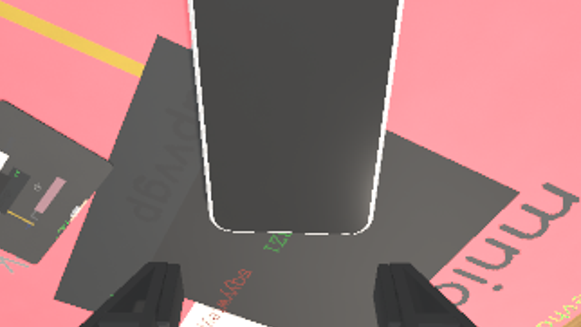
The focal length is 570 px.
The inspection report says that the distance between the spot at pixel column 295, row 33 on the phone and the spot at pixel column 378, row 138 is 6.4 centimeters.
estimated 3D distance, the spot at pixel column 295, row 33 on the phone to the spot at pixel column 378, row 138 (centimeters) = 6.4
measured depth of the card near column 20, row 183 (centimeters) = 29.5
